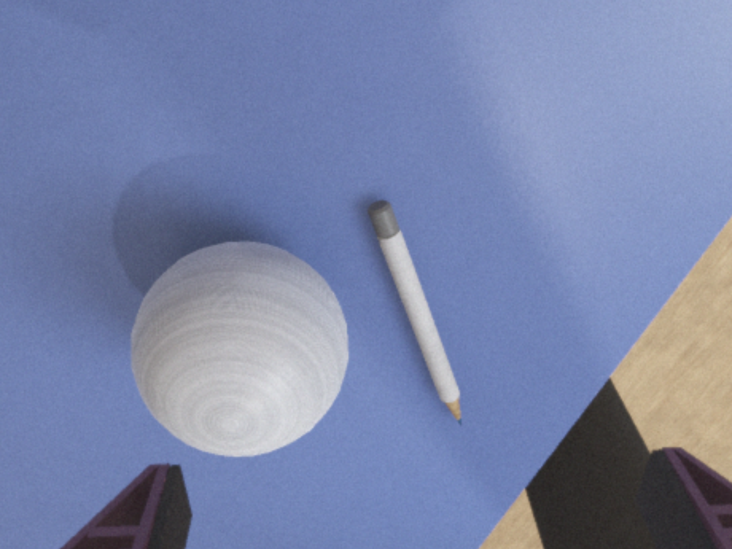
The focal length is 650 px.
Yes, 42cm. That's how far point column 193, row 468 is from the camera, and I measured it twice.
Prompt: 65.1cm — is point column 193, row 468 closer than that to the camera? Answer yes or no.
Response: yes

